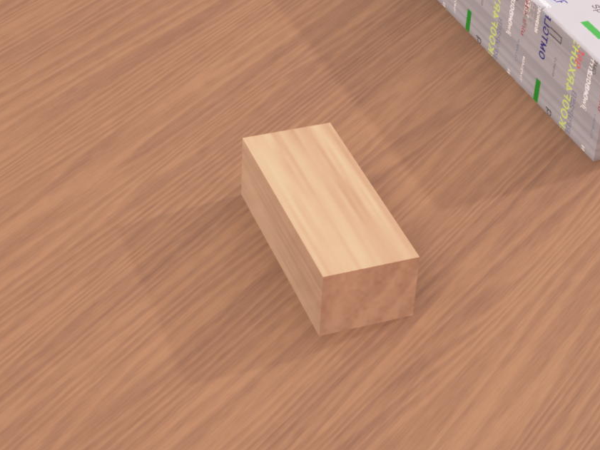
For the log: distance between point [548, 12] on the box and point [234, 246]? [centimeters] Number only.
16
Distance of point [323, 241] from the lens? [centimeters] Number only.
49
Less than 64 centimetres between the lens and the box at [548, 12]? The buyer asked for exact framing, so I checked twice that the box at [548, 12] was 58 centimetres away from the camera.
Yep.
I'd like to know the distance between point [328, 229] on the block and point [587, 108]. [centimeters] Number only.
13
